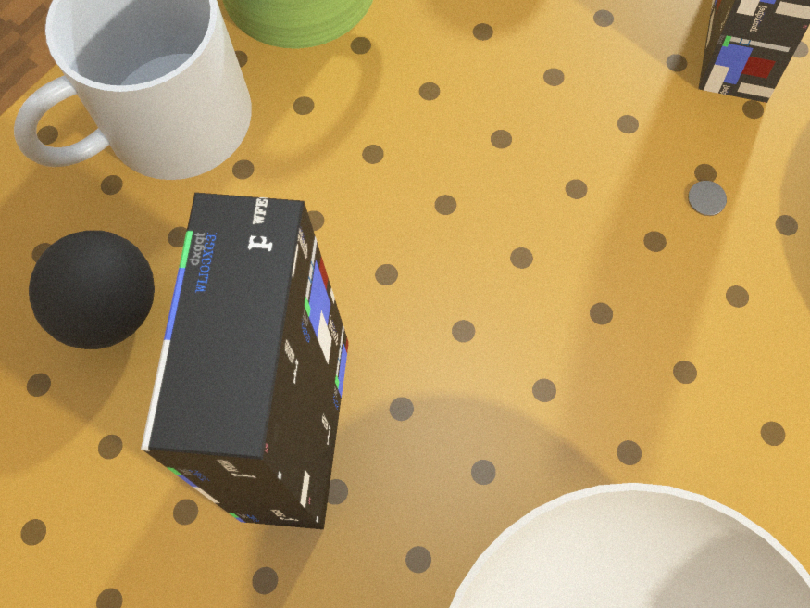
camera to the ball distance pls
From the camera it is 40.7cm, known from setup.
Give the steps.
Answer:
Depth ≈ 40.7 cm (given)
No estimate is needed, so the answer is 40.7 cm.
